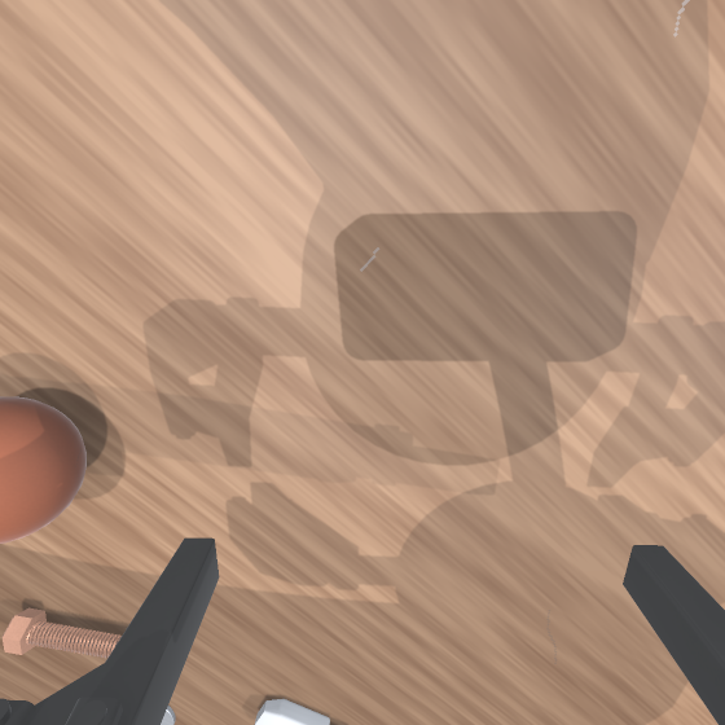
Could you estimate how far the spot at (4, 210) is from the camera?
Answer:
11.9 centimetres
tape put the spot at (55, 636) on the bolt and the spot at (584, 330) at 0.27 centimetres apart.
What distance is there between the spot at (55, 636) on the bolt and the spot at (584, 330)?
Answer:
0.27 centimetres can't be right. It looks like about 20.9 centimetres.
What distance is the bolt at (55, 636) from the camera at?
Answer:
16.3 centimetres
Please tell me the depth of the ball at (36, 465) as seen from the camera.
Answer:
11.3 centimetres
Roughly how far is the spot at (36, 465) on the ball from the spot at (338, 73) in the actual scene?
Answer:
12.2 centimetres
